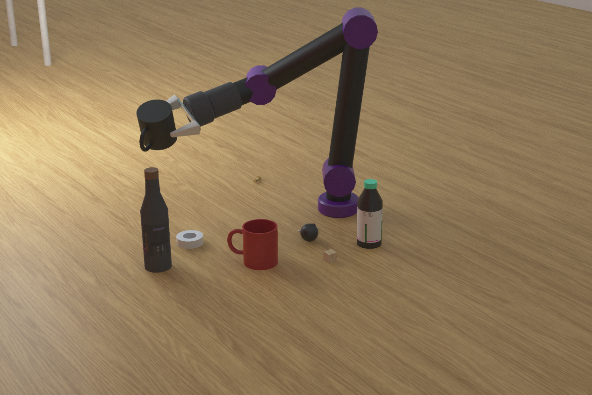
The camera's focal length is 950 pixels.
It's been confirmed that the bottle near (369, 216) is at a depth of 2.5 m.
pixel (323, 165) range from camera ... 2.8 m
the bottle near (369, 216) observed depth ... 2.5 m
